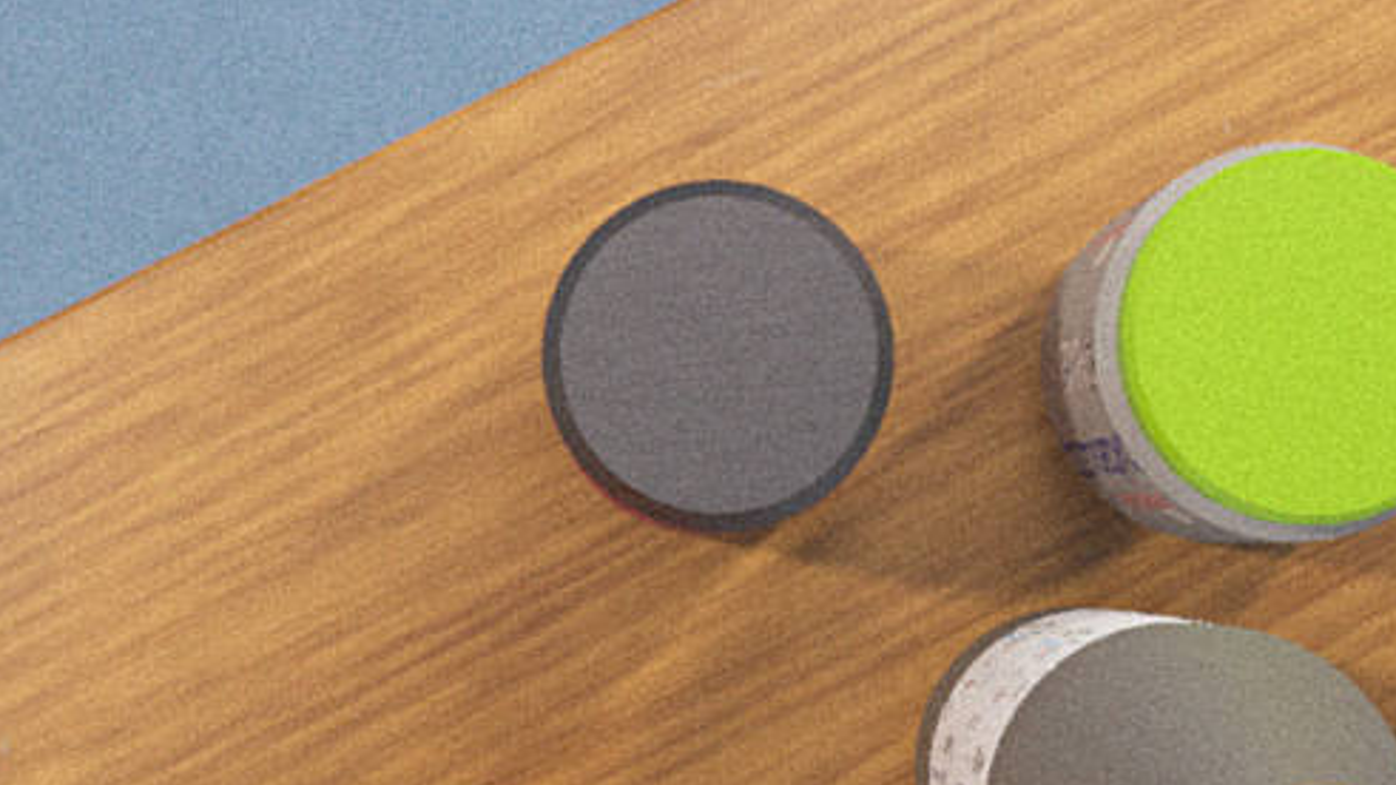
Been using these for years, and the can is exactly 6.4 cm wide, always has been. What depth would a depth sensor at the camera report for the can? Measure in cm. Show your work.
Real span = 6.4 cm (from the question)
Endpoints: (541, 356), (894, 356)
Span in pixels = 894 - 541 = 353 px
Focal length ≈ 3360 px
Distance = focal length × real span / span in pixels = 3360 × 6.4 / 353 = 60.9 cm
